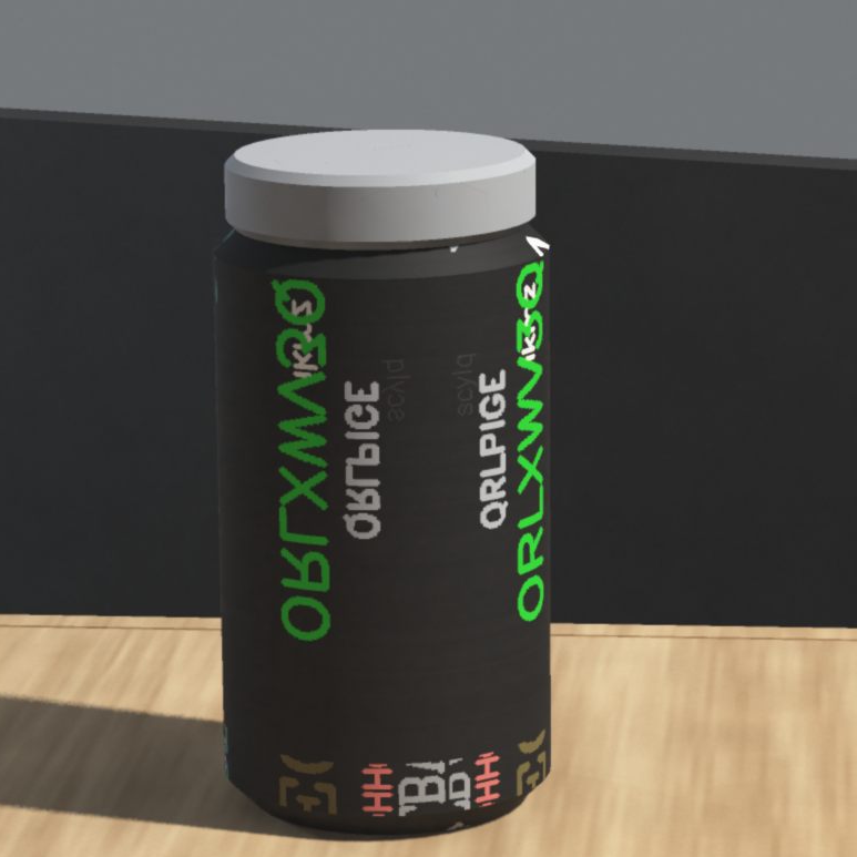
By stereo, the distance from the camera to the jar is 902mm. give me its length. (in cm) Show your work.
Distance from the camera ≈ 90.2 cm (from the question)
Endpoints: (380, 130), (383, 834)
Apparent span = sqrt((383 - 380)^2 + (834 - 130)^2) = 704 px
Focal length ≈ 4210 px
Physical span = distance from the camera * apparent span / focal length = 90.2 * 704 / 4210 = 15.1 cm
